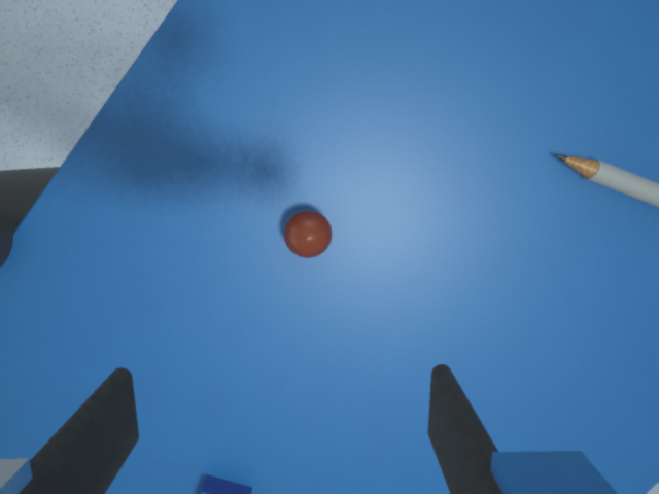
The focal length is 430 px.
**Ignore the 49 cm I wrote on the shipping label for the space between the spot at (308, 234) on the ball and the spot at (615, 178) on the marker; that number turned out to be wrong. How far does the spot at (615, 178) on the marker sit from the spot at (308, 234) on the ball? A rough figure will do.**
~26 cm

